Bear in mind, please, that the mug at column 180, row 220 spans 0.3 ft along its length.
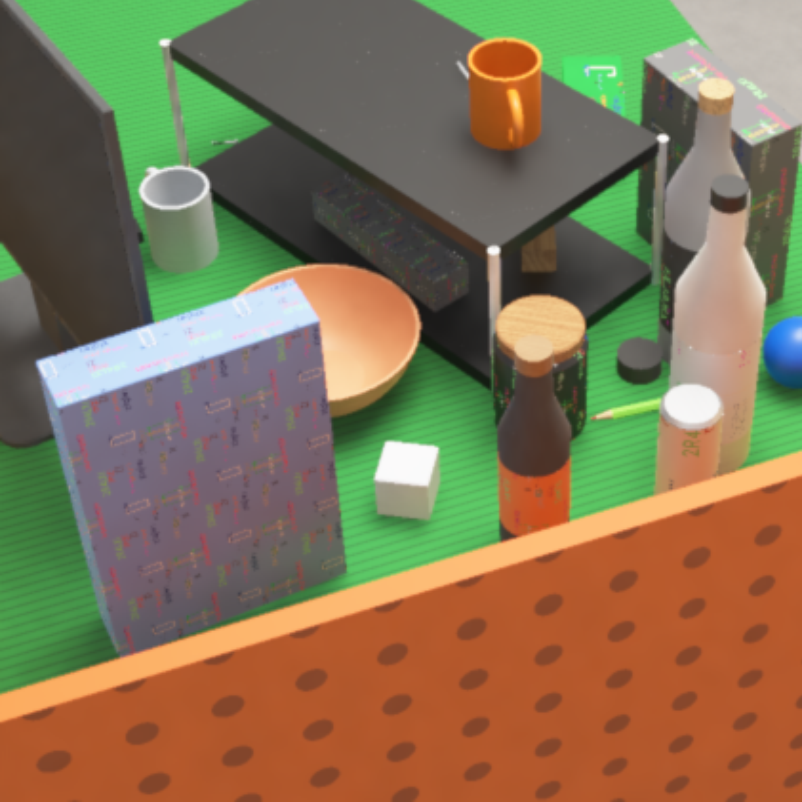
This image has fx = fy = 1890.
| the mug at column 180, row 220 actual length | 0.3 ft. |
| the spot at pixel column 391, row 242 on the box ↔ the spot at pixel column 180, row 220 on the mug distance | 0.6 ft. |
